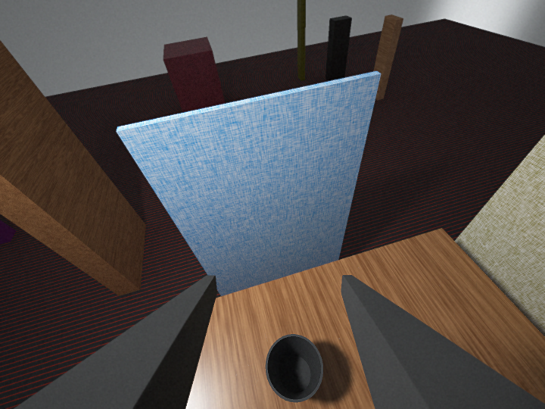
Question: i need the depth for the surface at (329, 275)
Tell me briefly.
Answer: The distance from the camera to the surface at (329, 275) is 49.6 centimetres.

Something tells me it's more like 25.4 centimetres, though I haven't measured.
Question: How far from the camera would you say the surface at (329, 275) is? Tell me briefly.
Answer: The surface at (329, 275) has a depth from the camera of 49.6 centimetres.

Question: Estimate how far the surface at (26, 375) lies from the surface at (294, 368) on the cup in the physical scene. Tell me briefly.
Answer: Straight-line distance, the surface at (294, 368) on the cup to the surface at (26, 375): 166.8 centimetres.

